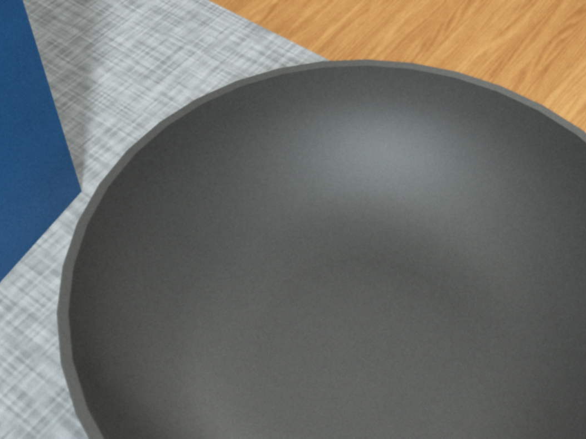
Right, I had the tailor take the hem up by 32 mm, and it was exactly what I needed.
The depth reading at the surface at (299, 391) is 246 mm.
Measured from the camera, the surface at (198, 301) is 258 mm away.
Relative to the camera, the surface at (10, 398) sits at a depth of 248 mm.
